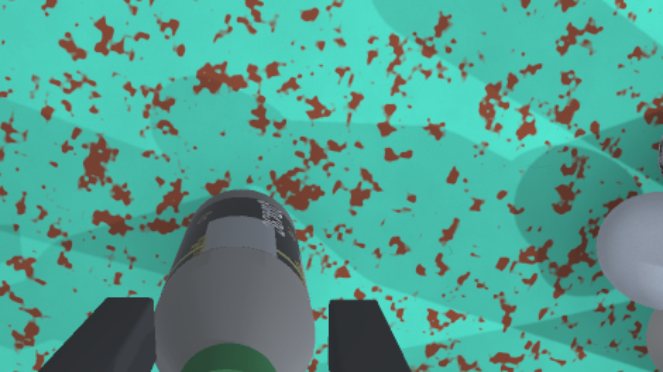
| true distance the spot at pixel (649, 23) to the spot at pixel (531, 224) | 11.3 cm |
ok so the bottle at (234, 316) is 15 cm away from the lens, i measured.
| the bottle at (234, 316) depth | 15 cm |
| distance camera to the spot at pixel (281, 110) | 24.1 cm |
